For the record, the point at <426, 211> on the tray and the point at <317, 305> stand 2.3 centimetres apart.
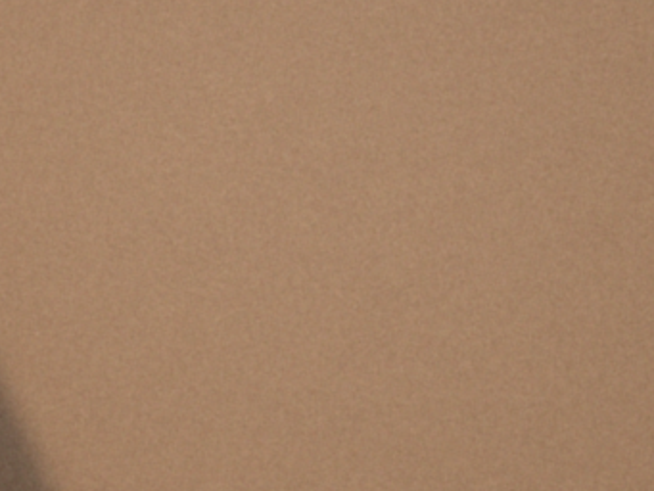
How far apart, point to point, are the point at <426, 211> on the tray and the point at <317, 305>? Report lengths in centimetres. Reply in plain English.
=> 2.3 centimetres
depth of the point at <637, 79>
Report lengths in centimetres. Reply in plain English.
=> 15.8 centimetres from the camera.
